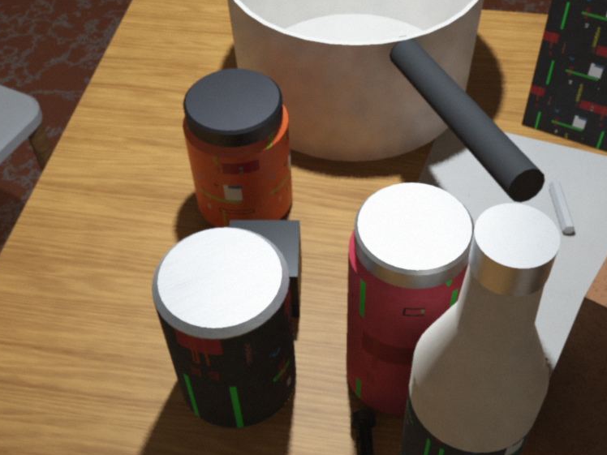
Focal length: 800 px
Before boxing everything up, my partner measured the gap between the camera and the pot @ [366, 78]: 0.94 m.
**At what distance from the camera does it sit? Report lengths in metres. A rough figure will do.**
0.94 m.

